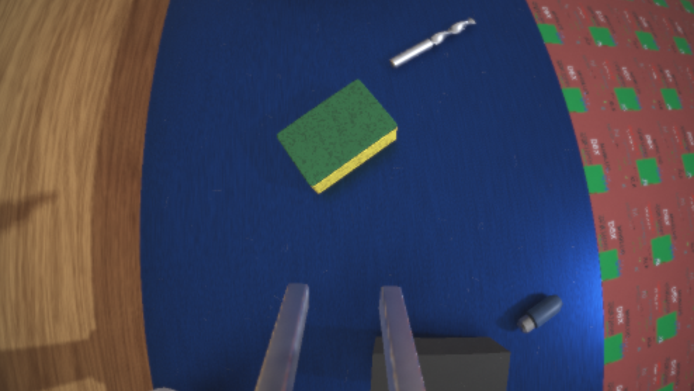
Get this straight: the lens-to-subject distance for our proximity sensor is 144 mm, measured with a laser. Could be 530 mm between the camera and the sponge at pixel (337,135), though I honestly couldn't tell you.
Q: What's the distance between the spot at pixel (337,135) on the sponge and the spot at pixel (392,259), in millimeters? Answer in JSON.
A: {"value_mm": 129}
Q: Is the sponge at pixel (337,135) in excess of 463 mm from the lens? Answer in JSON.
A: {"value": false}
